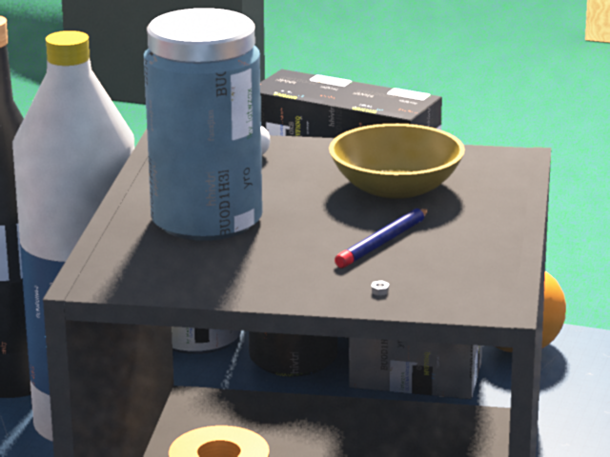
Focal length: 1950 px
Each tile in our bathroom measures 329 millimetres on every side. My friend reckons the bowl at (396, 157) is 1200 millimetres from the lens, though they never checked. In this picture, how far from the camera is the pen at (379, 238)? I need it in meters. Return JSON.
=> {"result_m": 1.25}
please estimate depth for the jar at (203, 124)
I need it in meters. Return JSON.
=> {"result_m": 1.23}
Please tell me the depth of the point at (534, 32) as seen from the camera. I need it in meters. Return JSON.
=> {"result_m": 4.29}
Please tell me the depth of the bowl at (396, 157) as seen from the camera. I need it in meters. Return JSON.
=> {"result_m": 1.37}
